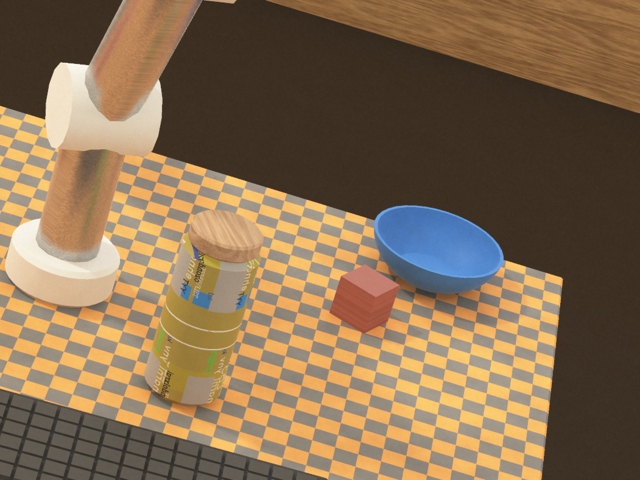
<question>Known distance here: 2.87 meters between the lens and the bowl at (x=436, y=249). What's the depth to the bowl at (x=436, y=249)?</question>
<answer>The camera is 2.87 meters from the bowl at (x=436, y=249).</answer>
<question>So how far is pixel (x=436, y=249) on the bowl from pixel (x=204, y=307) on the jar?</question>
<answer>I get 0.46 meters.</answer>
